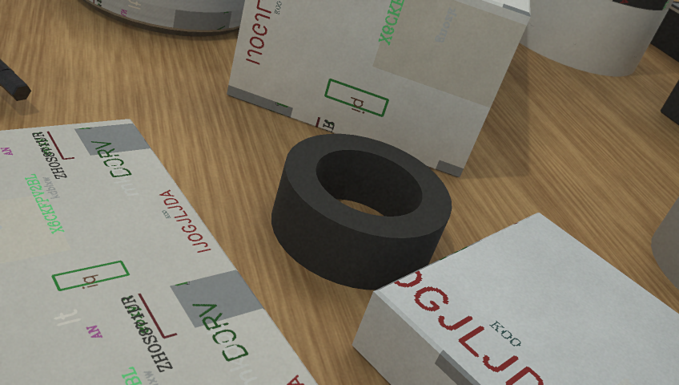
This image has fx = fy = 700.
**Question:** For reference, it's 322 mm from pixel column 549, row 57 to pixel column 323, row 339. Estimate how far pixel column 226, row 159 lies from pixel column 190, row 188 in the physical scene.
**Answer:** It comes to 26 mm.

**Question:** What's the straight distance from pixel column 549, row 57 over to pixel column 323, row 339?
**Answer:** No need to estimate: it's 322 mm.

